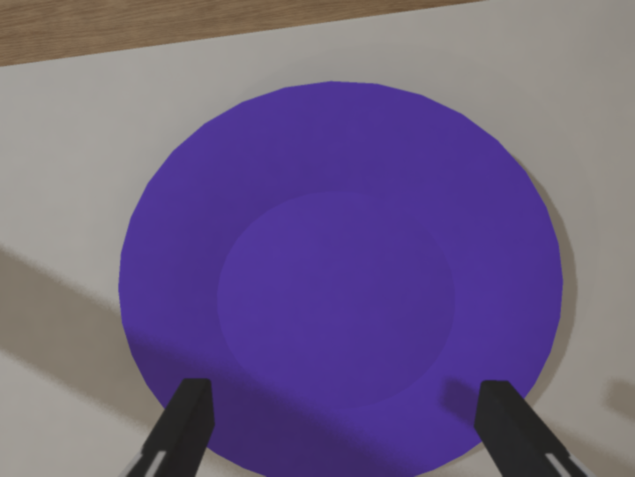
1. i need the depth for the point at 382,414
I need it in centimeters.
22.1 cm
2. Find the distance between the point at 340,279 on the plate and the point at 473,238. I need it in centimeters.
8.3 cm
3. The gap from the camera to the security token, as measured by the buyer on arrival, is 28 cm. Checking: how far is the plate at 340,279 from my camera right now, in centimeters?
19.9 cm
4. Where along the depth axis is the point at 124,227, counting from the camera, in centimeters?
19.9 cm
